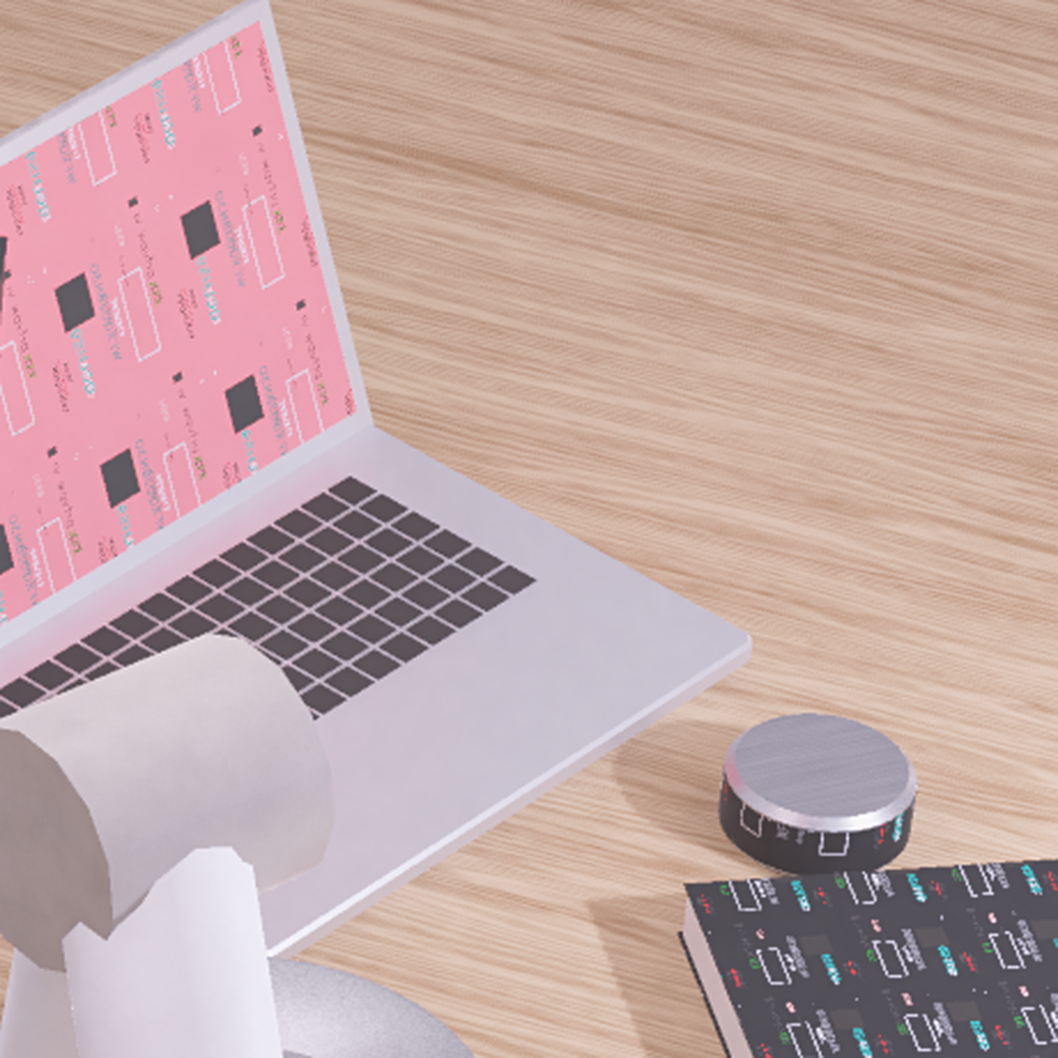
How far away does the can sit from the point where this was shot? 4.78 m
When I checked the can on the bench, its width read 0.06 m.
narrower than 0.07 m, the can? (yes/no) Yes
